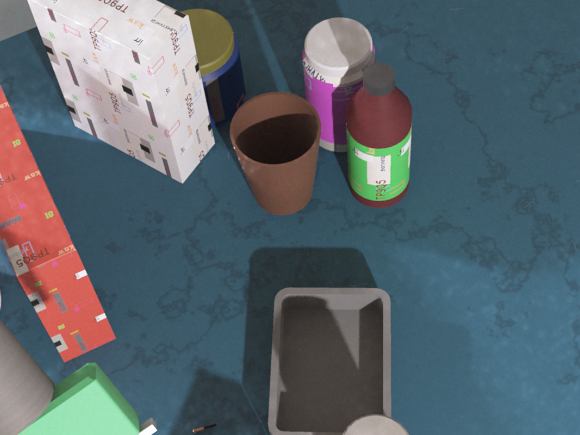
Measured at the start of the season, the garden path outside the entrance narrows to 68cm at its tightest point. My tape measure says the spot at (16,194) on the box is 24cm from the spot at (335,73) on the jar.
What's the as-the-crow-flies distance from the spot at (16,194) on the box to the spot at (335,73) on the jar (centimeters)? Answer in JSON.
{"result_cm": 24}

